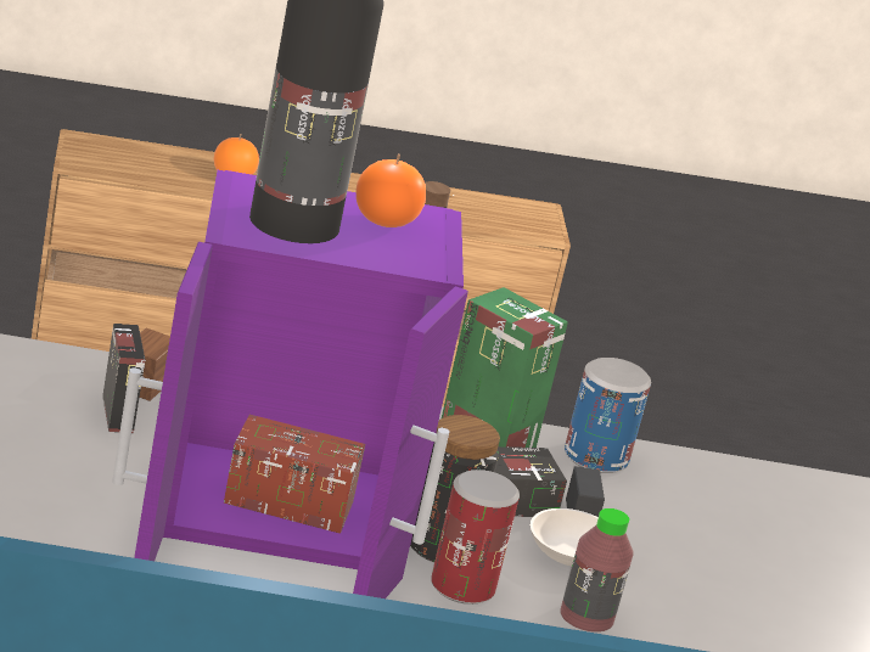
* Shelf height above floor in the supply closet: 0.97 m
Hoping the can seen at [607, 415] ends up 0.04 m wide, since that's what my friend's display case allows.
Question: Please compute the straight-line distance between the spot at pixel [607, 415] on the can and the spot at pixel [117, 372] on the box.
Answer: 0.54 m

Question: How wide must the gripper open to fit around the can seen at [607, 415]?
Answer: 0.07 m

